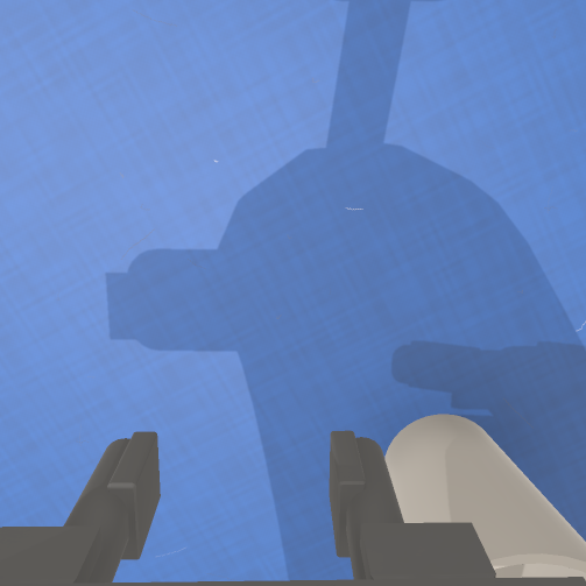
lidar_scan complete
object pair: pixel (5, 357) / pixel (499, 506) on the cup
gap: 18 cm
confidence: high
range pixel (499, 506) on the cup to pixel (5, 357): 18 cm
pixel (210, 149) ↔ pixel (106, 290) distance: 6.3 cm
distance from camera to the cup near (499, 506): 17.4 cm
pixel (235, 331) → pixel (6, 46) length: 12.3 cm
